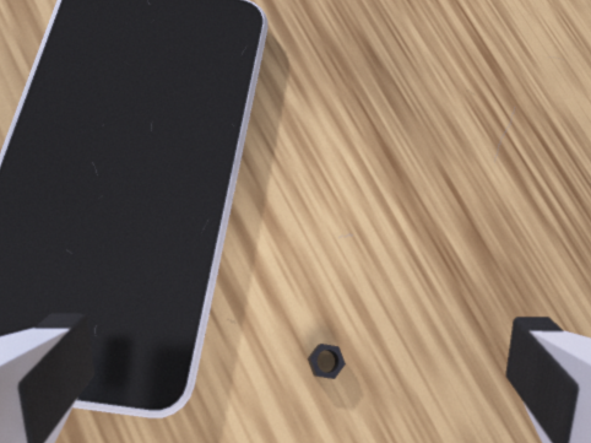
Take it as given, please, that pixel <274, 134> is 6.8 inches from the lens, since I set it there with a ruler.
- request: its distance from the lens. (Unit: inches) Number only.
6.8
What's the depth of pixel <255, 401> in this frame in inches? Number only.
5.8
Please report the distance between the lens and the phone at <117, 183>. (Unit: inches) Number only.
5.9
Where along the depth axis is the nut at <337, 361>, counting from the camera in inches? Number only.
5.9
